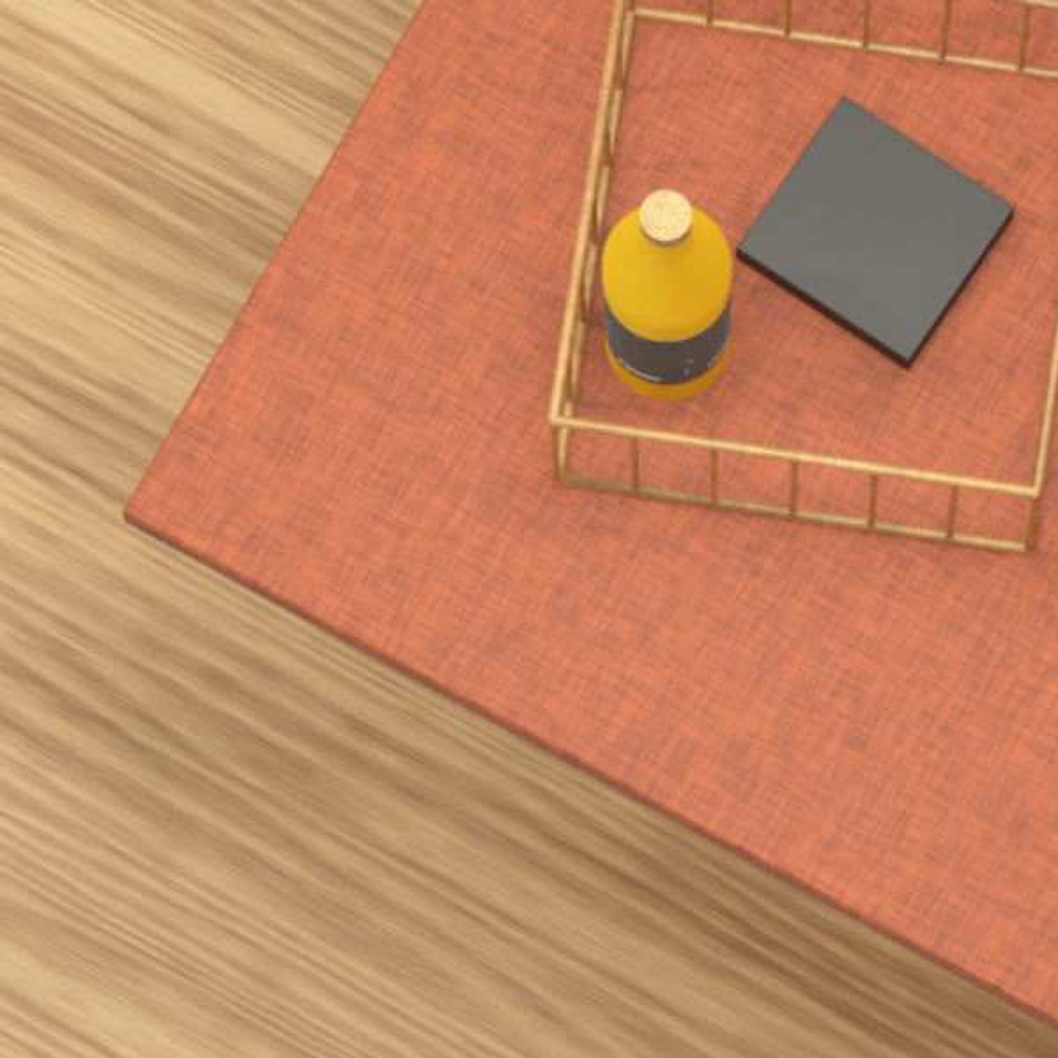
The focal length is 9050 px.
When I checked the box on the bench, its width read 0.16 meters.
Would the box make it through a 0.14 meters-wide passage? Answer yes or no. no
